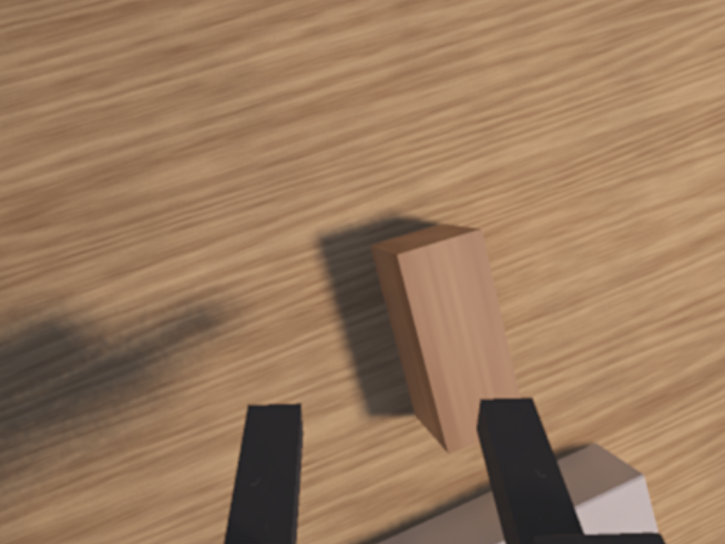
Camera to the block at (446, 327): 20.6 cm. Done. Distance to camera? 20.6 cm
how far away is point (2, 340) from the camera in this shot 20.8 cm
